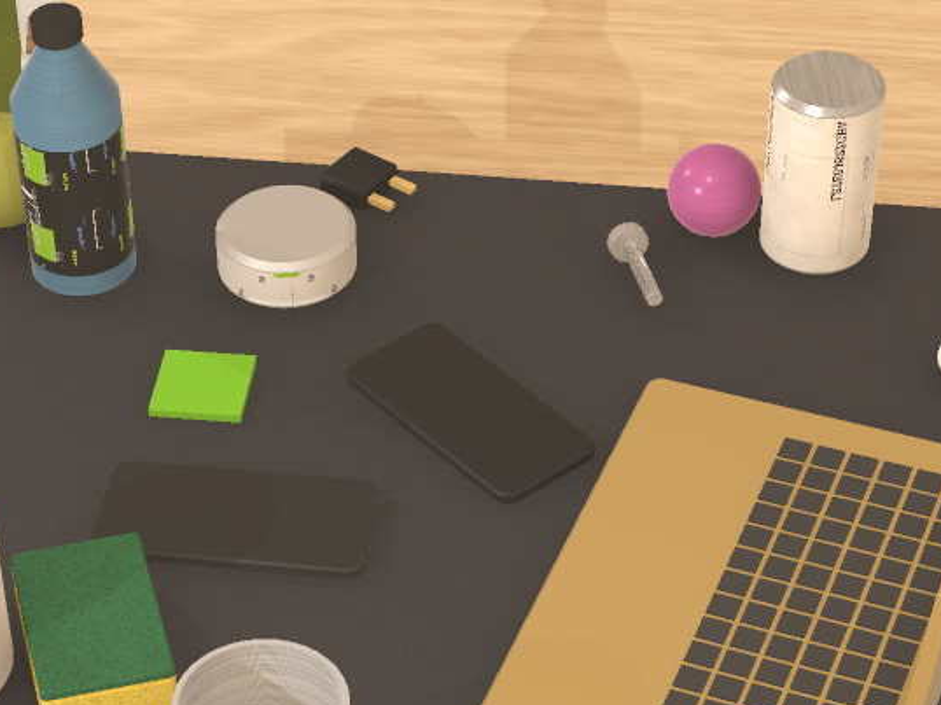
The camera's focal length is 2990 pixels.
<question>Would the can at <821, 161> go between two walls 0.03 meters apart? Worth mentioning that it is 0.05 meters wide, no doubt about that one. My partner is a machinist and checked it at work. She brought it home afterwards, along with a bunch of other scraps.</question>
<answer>No.</answer>
